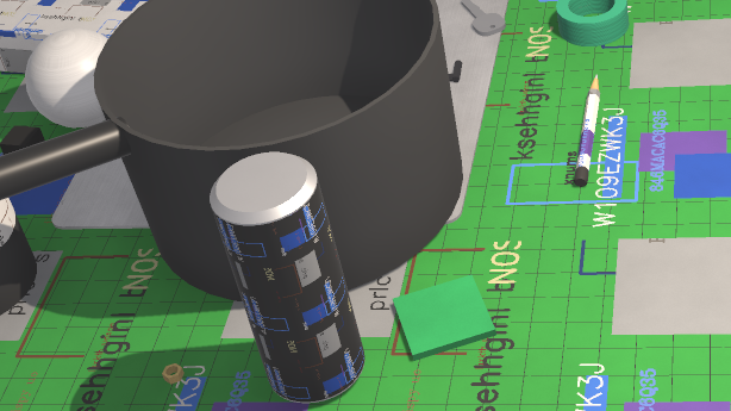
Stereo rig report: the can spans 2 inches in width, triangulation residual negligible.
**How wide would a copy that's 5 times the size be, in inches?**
That comes to 10 inches.

